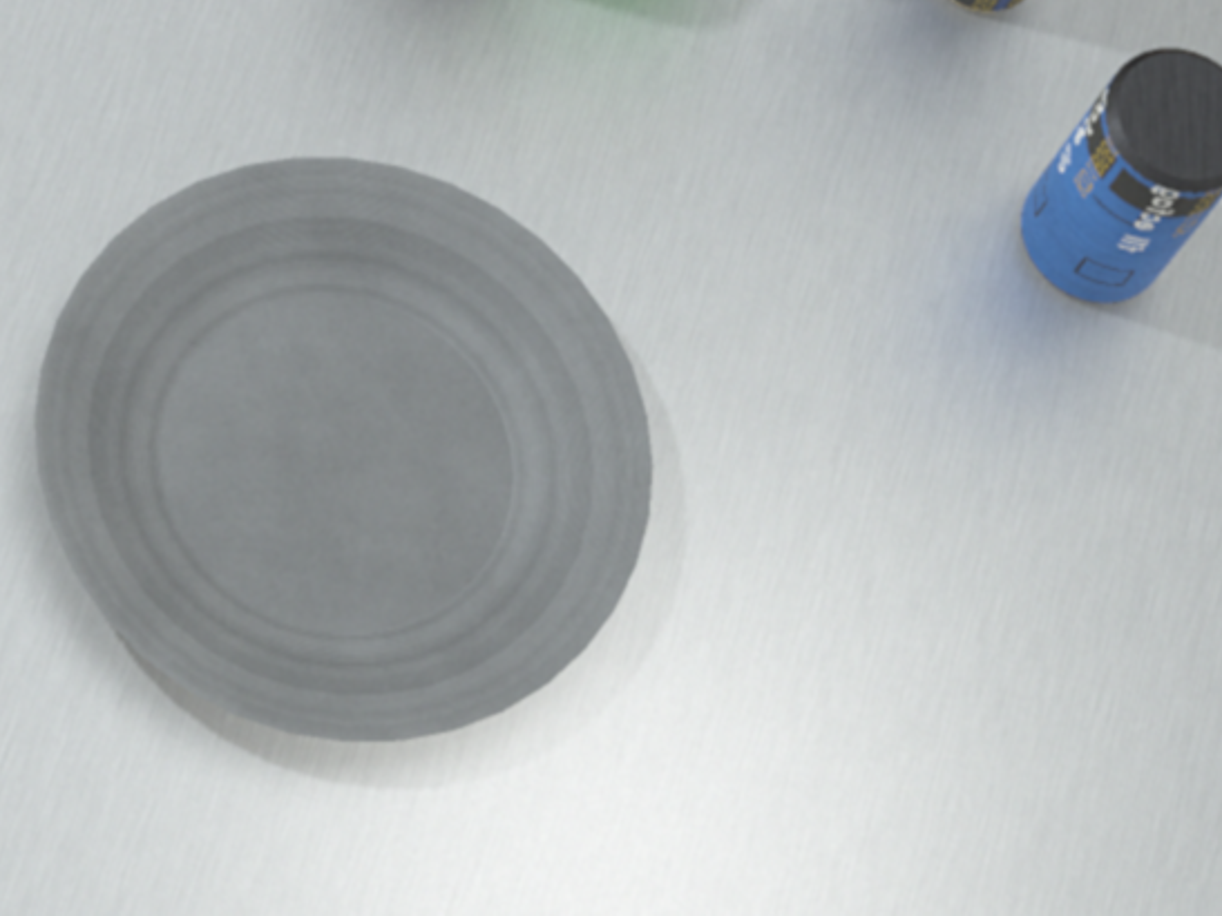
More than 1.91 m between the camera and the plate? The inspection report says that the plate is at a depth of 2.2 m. Yes
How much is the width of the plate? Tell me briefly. The width across the plate works out to 0.25 m.
